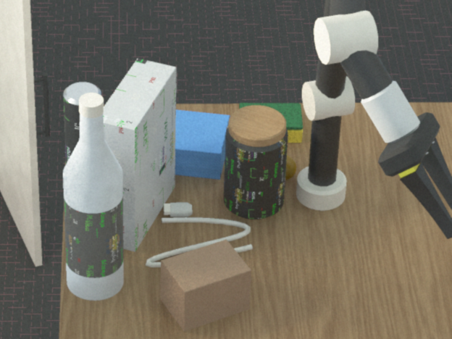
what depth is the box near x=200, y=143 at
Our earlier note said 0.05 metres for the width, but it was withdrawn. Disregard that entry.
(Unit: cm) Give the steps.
True span: about 7.0 cm
Opposite edges: (175, 142), (224, 147)
Span in pixels = sqrt((224 - 175)^2 + (147 - 142)^2) = 49 px
Focal length: about 1800 px
Depth = focal length * true span / span in pixels = 1800 * 7.0 / 49 = 257.1 cm
